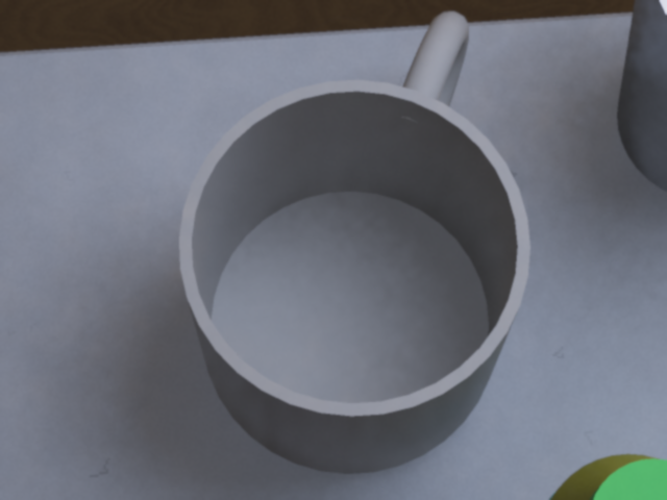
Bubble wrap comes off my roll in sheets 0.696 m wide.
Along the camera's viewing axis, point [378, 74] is 0.525 m out.
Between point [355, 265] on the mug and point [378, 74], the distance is 0.06 m.
